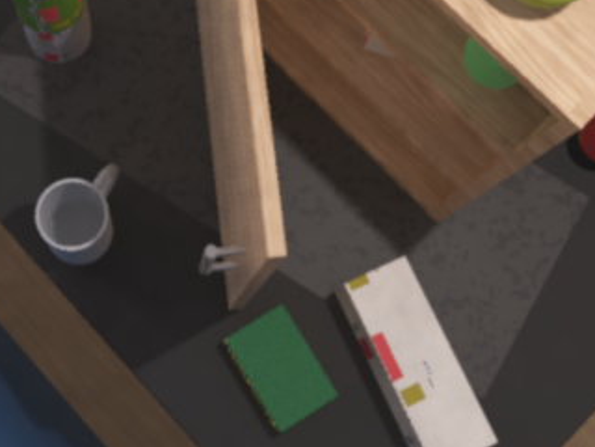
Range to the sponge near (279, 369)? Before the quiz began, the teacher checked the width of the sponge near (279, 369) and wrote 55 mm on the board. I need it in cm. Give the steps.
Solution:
Real size = 5.5 cm (as stated)
Edges: (251, 386), (310, 350)
Size in the image = sqrt((310 - 251)^2 + (386 - 350)^2) = 69 px
Focal length: about 1080 px
Distance from the camera = focal length * real size / size in the image = 1080 * 5.5 / 69 = 86.1 cm
